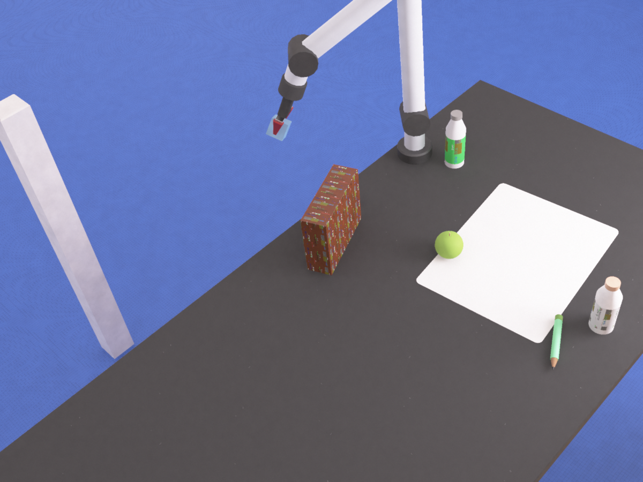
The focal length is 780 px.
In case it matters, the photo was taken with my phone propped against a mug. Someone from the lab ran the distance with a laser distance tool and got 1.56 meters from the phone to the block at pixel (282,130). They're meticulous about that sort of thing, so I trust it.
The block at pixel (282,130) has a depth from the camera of 1.56 meters.
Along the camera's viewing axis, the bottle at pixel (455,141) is 1.55 meters out.
